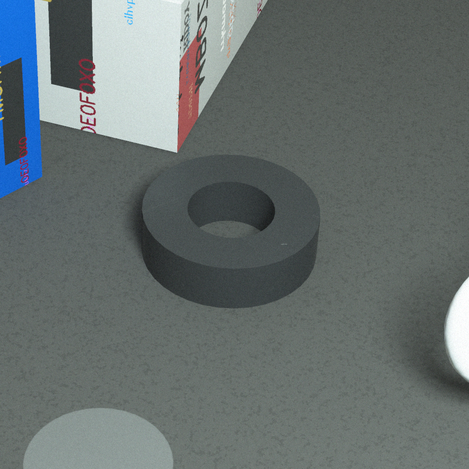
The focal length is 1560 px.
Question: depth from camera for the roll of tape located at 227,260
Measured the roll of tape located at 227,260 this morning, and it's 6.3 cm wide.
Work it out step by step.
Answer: Actual size = 6.3 cm (your figure)
Opposite edges: (142, 226), (318, 236)
Apparent size = √((318 − 142)² + (236 − 226)²) = 176 px
Depth = focal length × actual size / apparent size = 1560 × 6.3 / 176 = 55.8 cm
